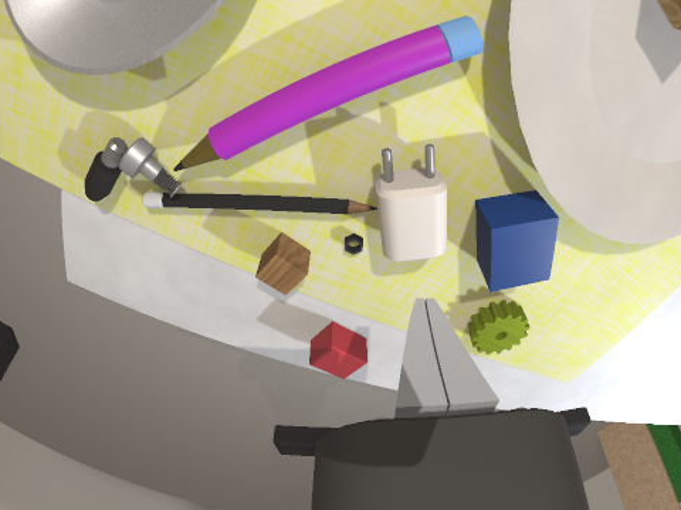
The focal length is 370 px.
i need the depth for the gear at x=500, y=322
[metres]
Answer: 0.219
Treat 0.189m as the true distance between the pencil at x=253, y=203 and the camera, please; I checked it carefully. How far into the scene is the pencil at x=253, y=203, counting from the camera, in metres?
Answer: 0.189
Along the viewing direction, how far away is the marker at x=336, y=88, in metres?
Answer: 0.143
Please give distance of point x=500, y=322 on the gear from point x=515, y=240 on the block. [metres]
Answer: 0.083
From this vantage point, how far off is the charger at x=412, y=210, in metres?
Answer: 0.169
